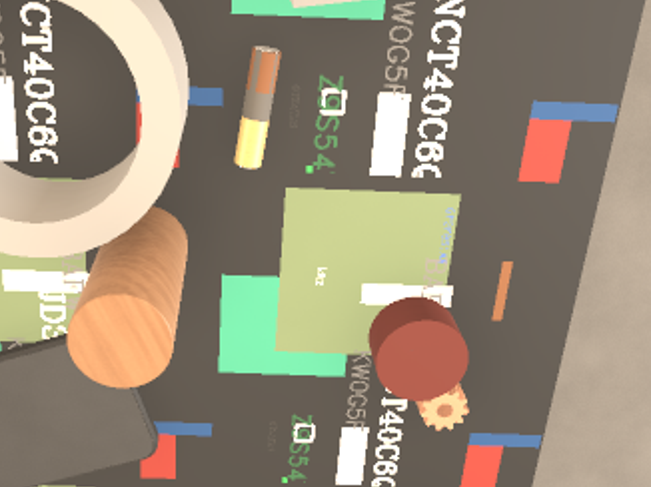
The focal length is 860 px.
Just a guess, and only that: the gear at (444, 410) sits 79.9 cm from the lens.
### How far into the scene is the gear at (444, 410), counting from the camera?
37.4 cm

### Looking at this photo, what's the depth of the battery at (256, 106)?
32.1 cm

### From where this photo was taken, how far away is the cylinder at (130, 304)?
26.4 cm

